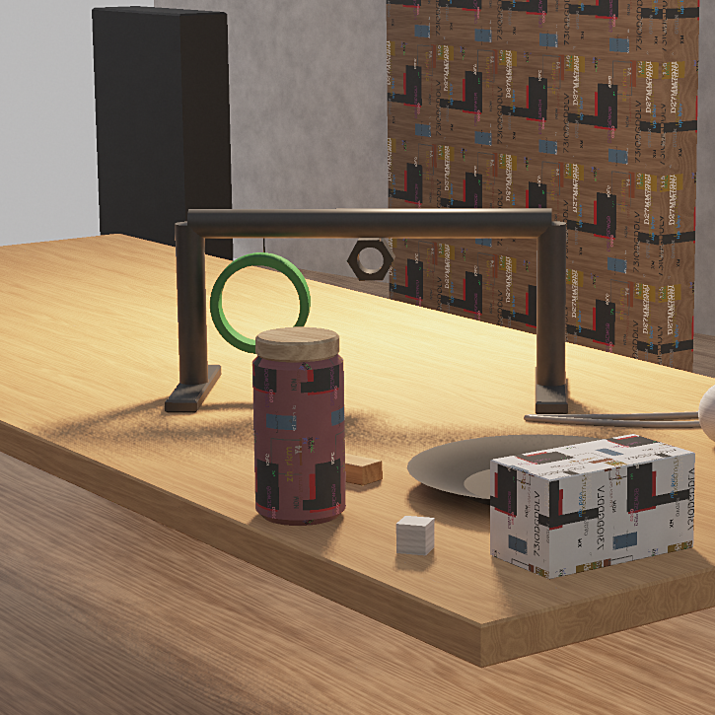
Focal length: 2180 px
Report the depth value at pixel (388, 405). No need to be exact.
Roughly 7 ft
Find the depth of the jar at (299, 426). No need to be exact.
Roughly 5 ft
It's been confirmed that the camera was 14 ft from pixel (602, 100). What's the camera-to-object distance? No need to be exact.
14 ft
